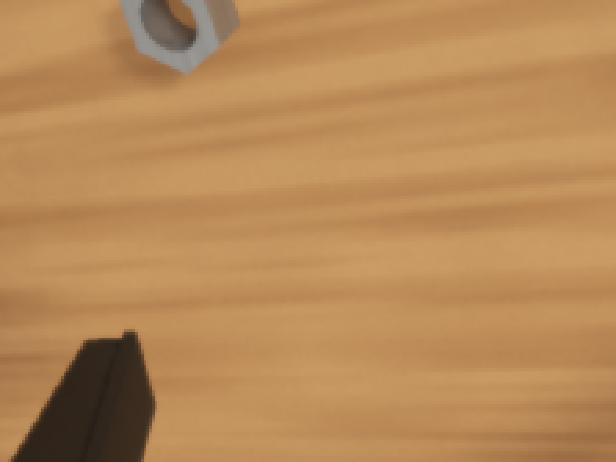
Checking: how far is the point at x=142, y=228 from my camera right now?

about 0.132 m

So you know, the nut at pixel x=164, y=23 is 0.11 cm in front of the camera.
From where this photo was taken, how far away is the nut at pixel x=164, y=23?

That 0.11 cm doesn't fit this picture. I'd estimate 0.11 m.

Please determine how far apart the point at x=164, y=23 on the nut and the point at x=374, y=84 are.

about 0.022 m

